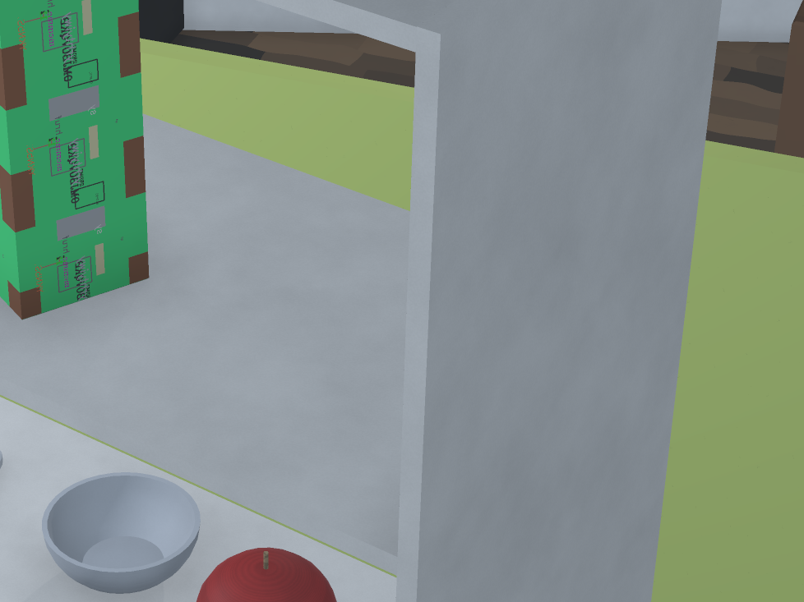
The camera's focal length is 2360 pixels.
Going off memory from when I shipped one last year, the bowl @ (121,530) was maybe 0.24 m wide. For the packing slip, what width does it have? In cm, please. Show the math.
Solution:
Depth ~ 128.8 cm
Opposite edges: (43, 533), (198, 533)
Size in the image = 198 - 43 = 155 px
True size = depth * size in the image / focal length = 128.8 * 155 / 2360 = 8.5 cm
